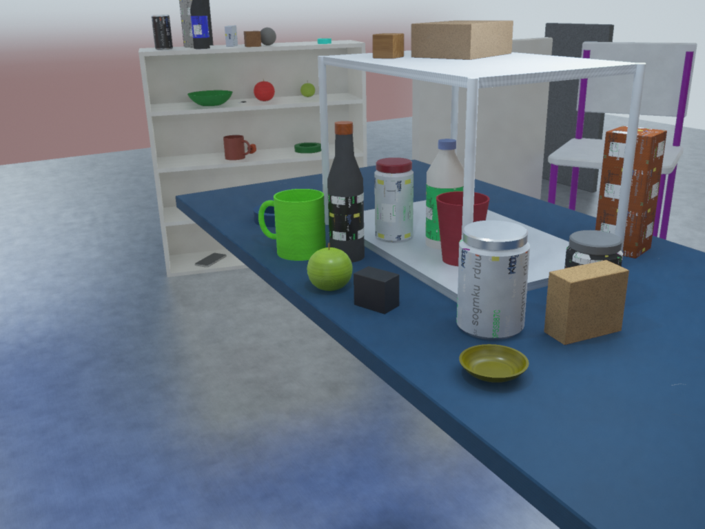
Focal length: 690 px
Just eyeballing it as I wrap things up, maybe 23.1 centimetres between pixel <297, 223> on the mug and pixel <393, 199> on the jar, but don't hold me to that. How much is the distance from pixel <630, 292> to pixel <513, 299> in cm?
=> Somewhere around 26.3 centimetres.
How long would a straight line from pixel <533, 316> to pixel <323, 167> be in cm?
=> roughly 54.6 centimetres
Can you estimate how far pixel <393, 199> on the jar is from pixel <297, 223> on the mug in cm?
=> Looks like 17.1 centimetres.
